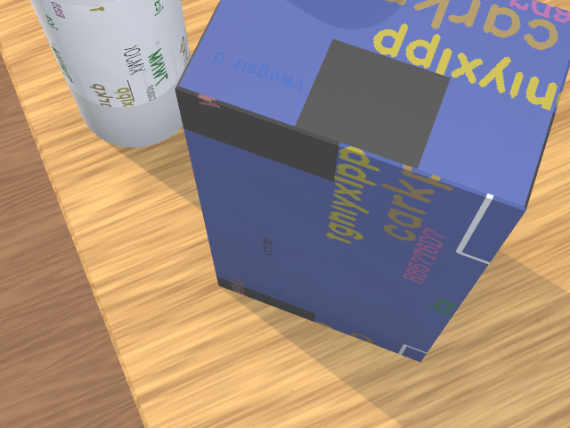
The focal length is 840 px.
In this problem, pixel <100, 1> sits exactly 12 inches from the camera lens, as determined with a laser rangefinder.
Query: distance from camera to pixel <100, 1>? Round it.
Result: 12 inches
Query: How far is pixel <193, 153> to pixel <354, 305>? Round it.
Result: 4 inches
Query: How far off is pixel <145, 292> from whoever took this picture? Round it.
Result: 15 inches
